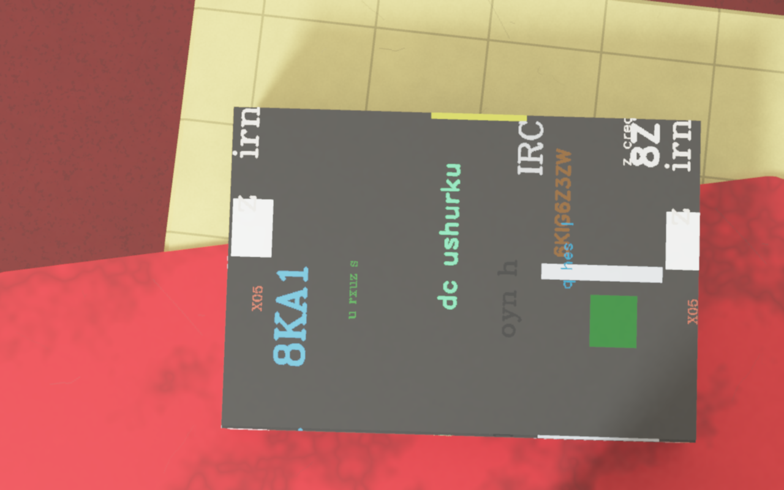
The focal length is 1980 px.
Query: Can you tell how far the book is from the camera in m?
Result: around 0.772 m
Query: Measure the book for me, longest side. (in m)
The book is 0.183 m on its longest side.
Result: 0.183 m
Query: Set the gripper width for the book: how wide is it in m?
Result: around 0.125 m
